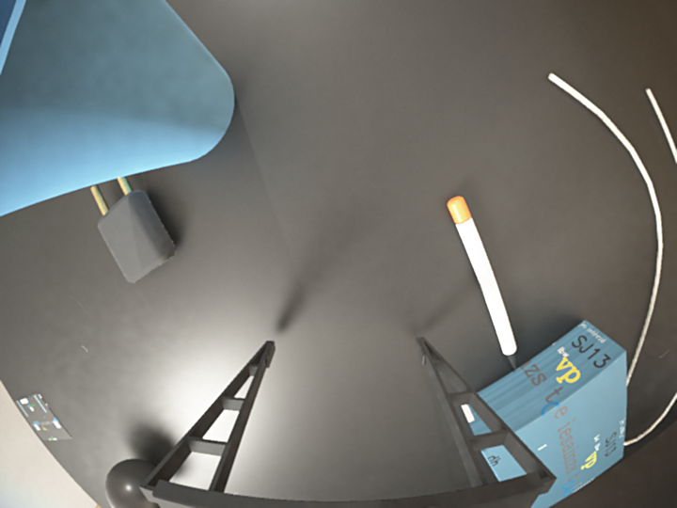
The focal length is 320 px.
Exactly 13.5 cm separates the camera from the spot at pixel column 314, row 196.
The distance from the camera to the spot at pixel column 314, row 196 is 13.5 cm.
